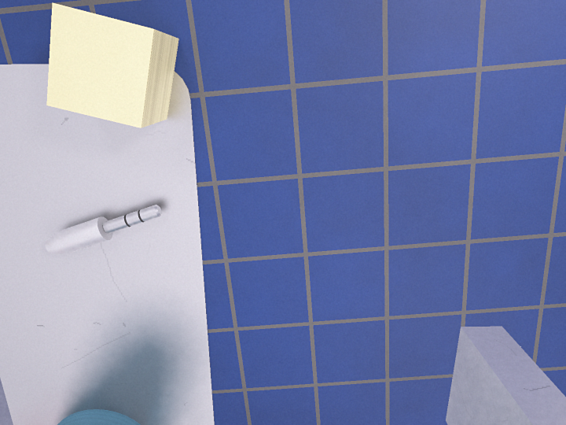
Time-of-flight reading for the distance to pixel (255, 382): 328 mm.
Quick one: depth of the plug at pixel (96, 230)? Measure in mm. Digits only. 267
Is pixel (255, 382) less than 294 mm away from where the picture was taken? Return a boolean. False
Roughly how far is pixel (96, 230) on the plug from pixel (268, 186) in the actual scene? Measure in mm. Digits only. 118
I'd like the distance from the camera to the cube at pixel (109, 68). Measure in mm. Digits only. 204
